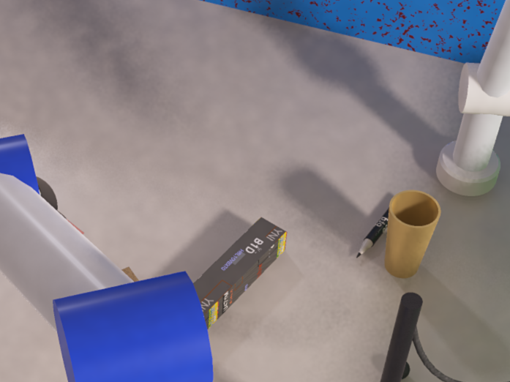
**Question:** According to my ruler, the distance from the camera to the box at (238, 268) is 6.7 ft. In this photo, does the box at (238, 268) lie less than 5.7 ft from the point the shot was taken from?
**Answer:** no

